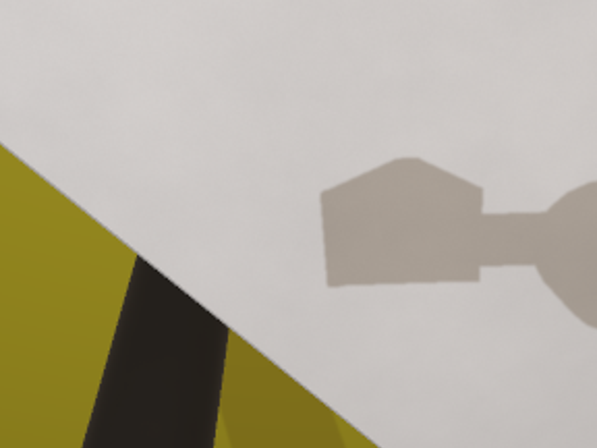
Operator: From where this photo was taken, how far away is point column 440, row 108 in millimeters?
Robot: About 268 millimeters from the camera.
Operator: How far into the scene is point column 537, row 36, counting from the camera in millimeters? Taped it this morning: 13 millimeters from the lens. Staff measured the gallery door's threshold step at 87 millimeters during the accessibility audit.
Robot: Roughly 256 millimeters. The 13 millimeters figure must have the wrong number or unit.
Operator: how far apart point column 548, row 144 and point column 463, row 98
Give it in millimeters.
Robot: Just about 29 millimeters.
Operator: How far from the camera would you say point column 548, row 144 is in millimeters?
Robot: Around 273 millimeters.
